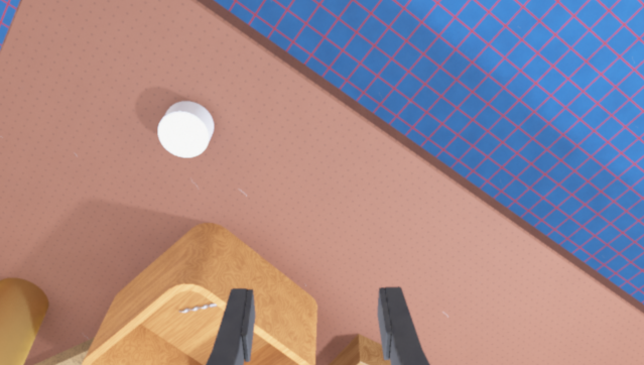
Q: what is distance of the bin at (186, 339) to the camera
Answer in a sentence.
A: The bin at (186, 339) sits about 23.8 inches away.
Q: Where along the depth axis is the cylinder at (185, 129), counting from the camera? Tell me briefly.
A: 17.6 inches or so.
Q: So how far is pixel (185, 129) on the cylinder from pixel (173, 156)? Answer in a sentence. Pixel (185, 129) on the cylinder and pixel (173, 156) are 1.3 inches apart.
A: That's given as 1.3 inches.
